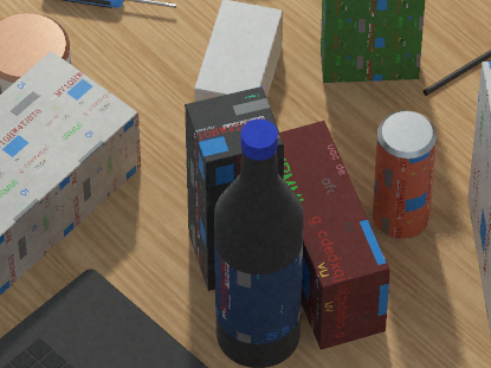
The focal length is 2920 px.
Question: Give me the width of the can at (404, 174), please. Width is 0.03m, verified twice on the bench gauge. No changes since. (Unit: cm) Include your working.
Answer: Physical span ~ 3.0 cm (given)
There's nothing to calculate: the width is 3.0 cm.
